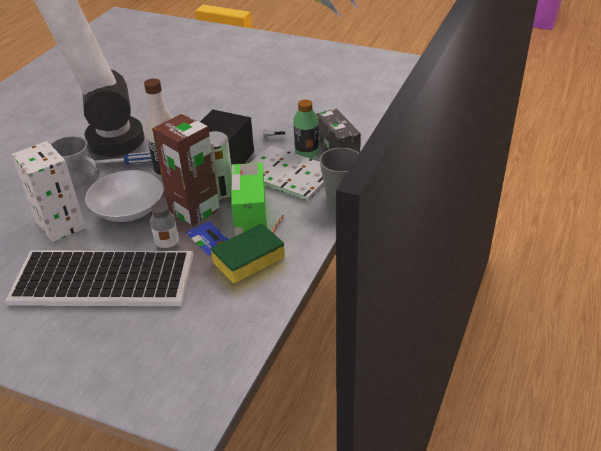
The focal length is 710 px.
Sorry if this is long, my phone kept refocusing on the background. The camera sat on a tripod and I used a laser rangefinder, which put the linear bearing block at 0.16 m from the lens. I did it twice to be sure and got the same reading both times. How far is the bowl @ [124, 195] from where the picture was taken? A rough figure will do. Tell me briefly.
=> Measured from the camera, the bowl @ [124, 195] is 1.4 m away.
